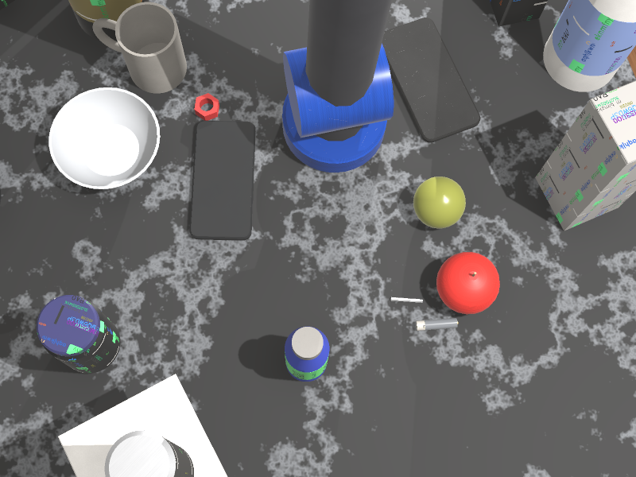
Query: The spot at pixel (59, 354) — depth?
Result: Approximately 845 millimetres
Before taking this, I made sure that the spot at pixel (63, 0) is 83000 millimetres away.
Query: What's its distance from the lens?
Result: It looks closer to 1070 millimetres, so I'd double-check that 83000 millimetres.
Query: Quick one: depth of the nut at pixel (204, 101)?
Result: Approximately 1027 millimetres
